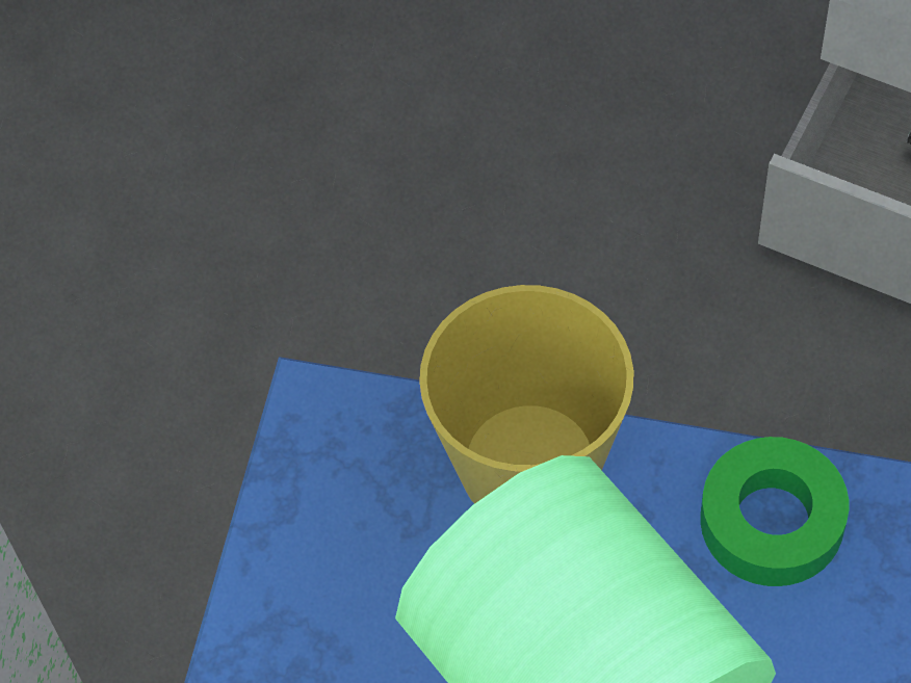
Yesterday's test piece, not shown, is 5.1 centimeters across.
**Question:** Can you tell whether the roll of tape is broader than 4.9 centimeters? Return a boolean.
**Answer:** true

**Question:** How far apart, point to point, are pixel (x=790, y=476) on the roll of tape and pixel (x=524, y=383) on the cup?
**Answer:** ~12.5 centimeters

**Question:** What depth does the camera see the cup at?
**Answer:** ~99.3 centimeters

